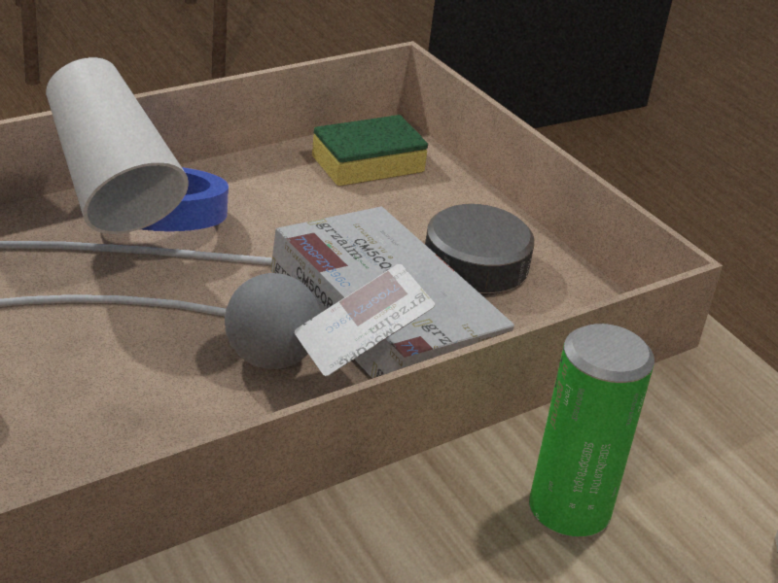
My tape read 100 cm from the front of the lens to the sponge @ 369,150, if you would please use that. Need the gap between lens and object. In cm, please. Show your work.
Depth = 100.0 cm (from the question)
Answer: 100.0 cm
